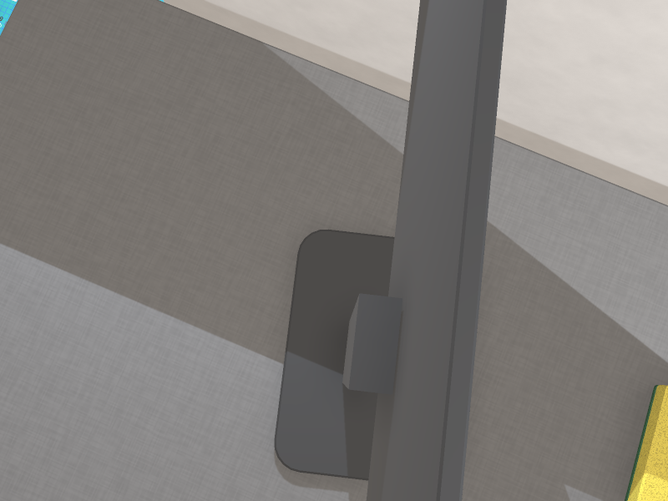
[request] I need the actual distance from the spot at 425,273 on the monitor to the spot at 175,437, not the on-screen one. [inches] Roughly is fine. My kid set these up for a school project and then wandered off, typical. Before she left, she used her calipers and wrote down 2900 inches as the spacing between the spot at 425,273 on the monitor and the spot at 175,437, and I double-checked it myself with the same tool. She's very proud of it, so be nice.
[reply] I think there's been a mix-up: it looks like 17 inches, not 2900 inches.
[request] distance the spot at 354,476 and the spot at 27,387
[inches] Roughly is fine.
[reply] 12 inches
